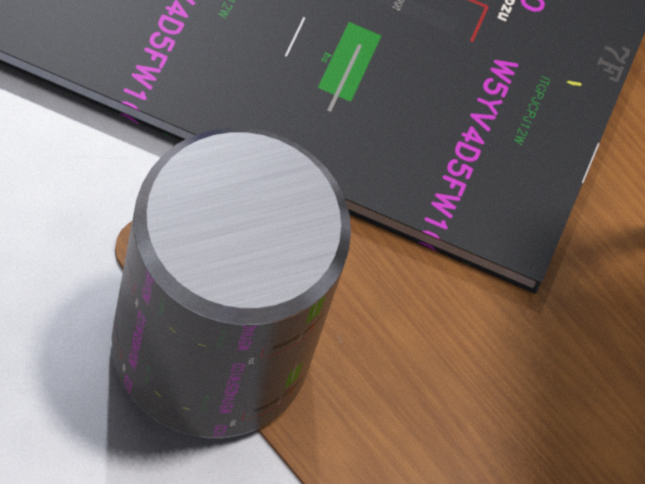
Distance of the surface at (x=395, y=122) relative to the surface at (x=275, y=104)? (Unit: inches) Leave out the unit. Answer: 1.8
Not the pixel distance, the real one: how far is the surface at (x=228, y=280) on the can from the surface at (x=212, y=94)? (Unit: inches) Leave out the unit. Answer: 6.3
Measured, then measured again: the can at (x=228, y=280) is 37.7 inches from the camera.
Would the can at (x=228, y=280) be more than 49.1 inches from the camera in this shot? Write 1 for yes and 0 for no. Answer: 0
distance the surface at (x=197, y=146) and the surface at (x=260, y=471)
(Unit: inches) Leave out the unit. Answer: 5.5
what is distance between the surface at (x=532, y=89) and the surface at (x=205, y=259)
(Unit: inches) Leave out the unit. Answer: 8.4
